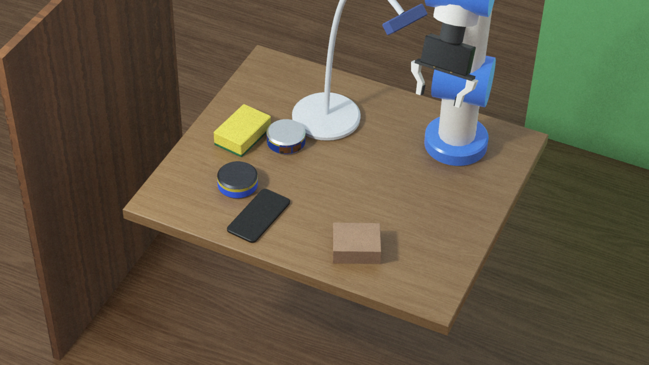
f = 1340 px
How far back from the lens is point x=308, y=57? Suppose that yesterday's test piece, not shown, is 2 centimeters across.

415 centimeters.

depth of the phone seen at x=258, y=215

277 centimeters.

